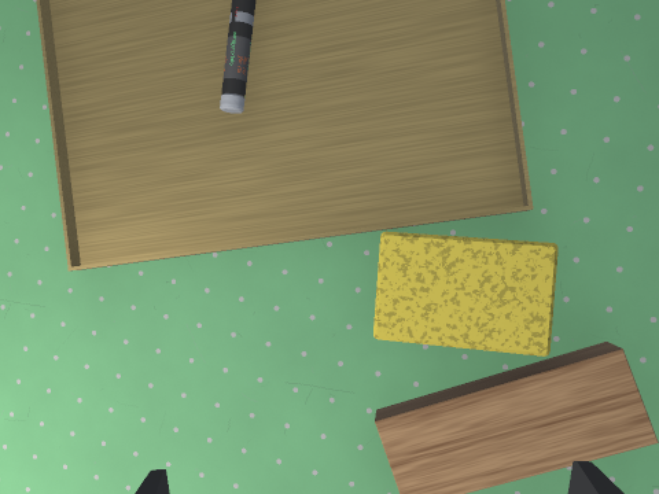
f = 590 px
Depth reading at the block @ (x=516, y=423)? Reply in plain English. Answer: About 31.2 centimetres.
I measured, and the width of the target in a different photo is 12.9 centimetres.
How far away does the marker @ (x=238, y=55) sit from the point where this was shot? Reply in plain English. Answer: The depth is 33.7 centimetres.
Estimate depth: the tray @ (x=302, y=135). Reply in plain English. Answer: Roughly 34.7 centimetres.
